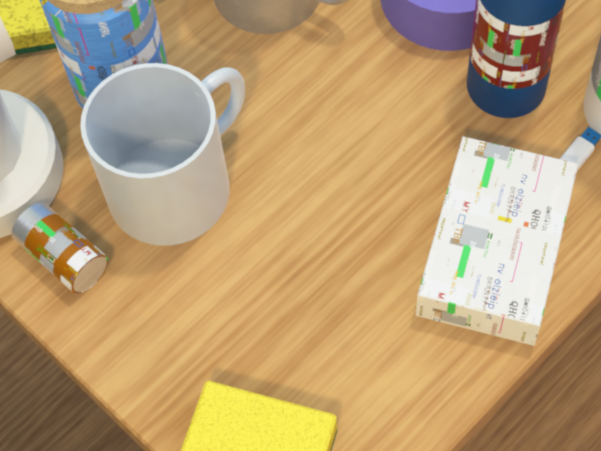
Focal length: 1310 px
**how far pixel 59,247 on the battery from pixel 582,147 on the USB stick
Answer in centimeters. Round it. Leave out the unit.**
37

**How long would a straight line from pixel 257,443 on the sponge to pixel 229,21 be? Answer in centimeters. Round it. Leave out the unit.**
35

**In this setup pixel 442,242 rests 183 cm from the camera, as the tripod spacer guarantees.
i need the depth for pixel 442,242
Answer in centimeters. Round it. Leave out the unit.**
183

